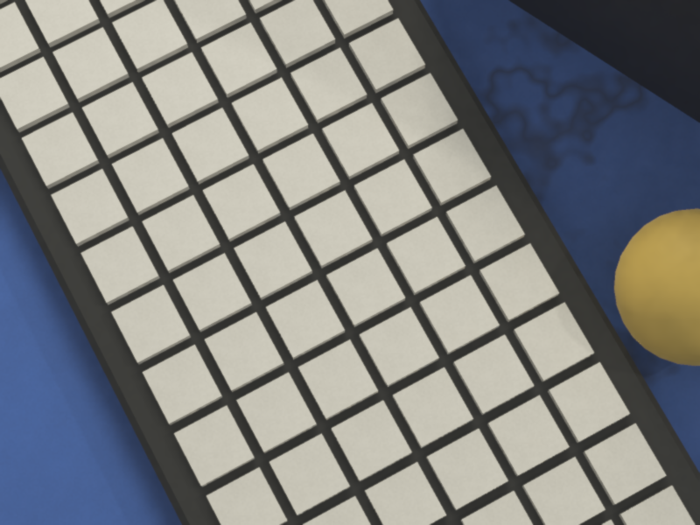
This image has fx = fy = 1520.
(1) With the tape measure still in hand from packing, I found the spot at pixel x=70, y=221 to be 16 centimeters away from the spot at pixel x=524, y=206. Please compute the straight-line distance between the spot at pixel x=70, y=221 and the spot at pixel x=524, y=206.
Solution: 16 centimeters
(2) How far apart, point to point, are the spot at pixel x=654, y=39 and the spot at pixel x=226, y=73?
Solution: 15.1 centimeters
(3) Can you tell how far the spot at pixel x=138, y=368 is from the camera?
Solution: 52.4 centimeters
